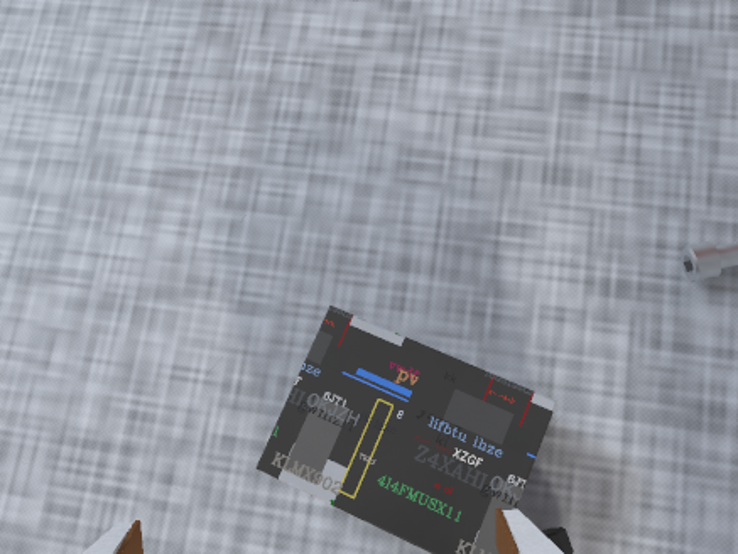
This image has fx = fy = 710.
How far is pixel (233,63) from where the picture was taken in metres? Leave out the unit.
0.352

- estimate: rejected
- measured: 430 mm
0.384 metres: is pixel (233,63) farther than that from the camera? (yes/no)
yes

